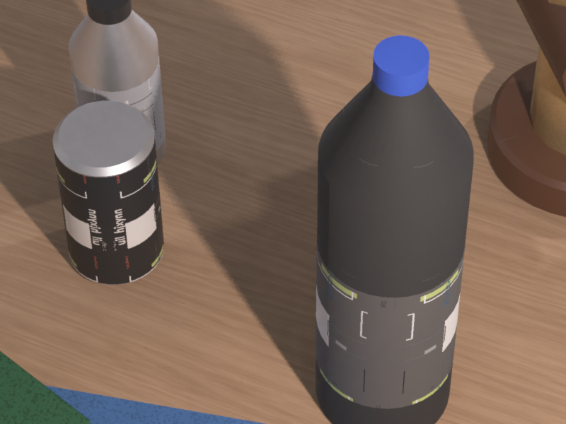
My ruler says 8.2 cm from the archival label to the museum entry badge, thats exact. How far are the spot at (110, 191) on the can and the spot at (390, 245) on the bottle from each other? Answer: 23.8 cm
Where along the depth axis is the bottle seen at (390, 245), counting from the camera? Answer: 109.9 cm
